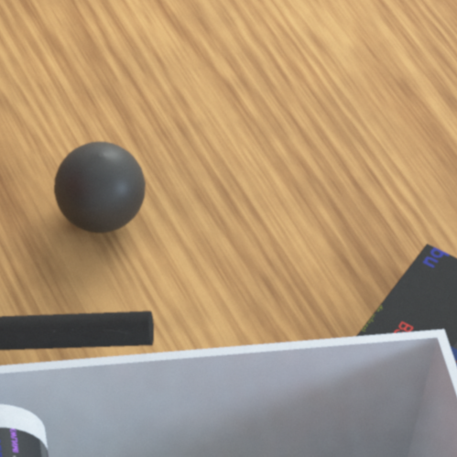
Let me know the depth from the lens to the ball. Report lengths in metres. Close to 1.37 metres.
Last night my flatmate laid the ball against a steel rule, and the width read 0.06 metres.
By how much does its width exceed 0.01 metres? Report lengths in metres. That comes to 0.05 metres.
